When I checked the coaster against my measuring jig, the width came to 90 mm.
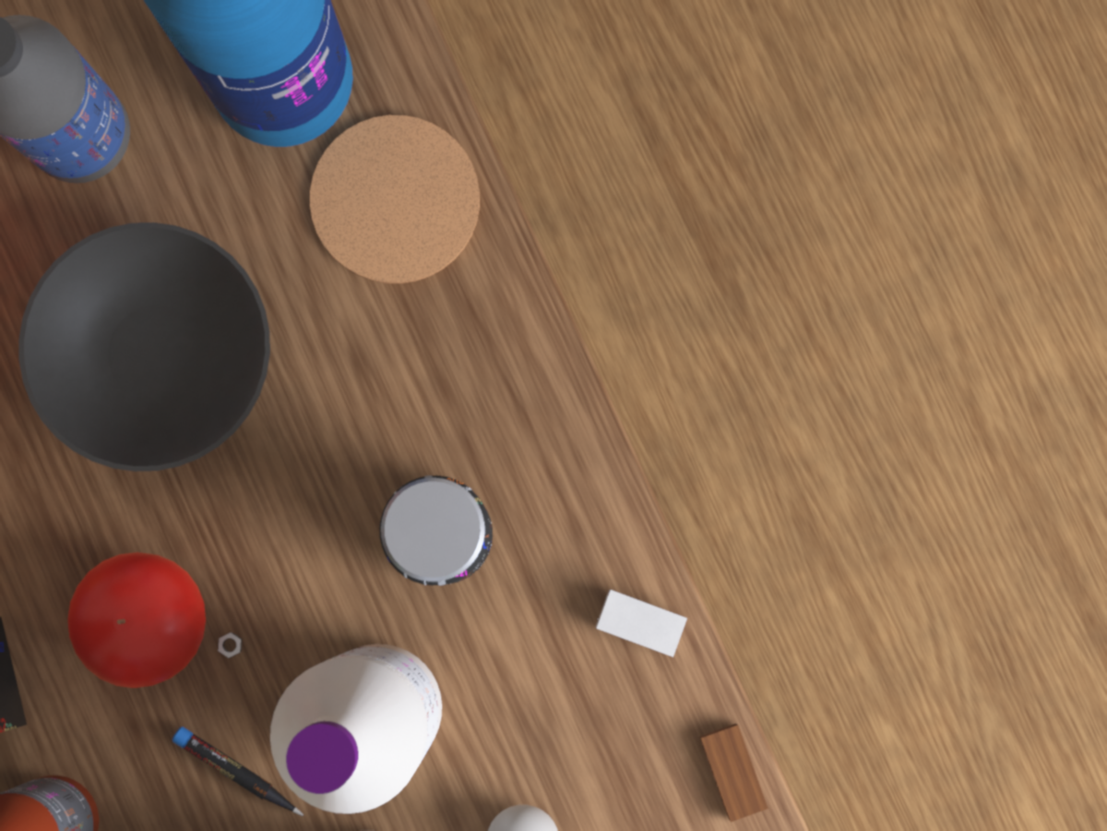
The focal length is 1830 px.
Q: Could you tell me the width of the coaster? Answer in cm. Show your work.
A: Physical size = 9.0 cm (from the question)
There's nothing to calculate: the width is 9.0 cm.
